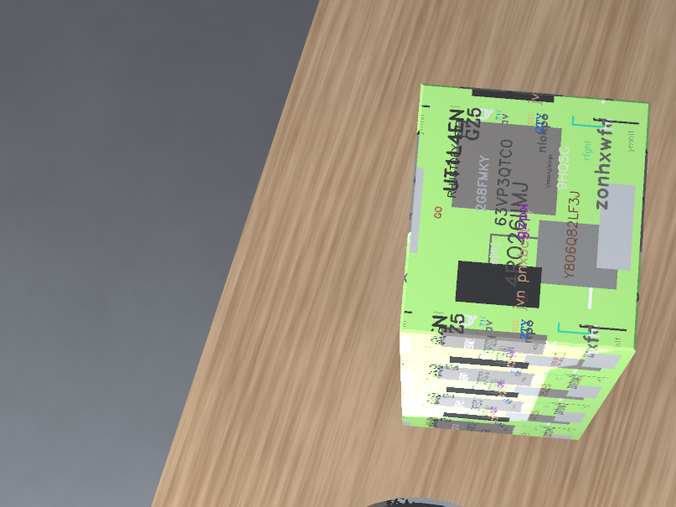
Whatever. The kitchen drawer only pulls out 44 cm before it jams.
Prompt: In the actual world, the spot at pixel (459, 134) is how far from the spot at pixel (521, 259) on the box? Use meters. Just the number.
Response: 0.04

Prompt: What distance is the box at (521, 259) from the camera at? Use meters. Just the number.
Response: 0.565

